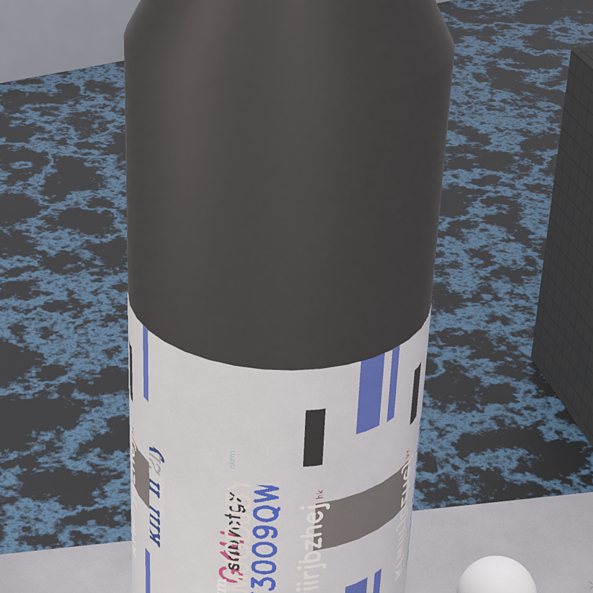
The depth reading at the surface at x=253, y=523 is 0.428 metres.
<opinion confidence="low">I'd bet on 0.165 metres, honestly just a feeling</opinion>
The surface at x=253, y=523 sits 0.428 metres from the camera.
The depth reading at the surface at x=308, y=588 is 0.441 metres.
